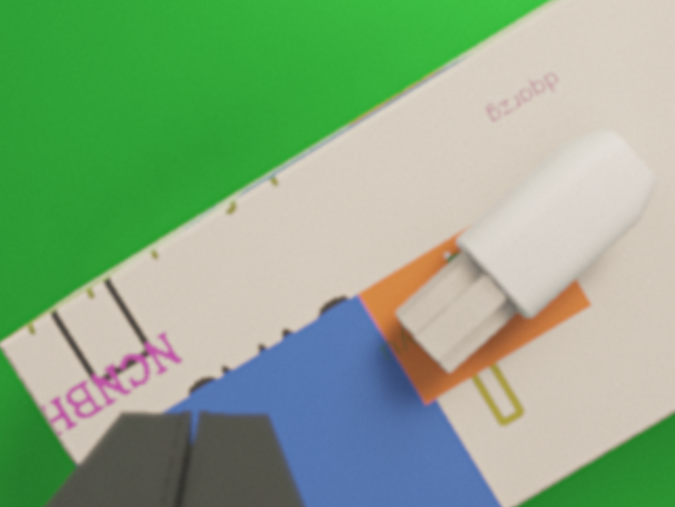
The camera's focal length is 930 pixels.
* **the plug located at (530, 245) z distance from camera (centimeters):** 14.3
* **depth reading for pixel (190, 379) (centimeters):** 15.8
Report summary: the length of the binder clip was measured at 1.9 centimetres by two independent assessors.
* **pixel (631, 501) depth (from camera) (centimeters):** 22.2
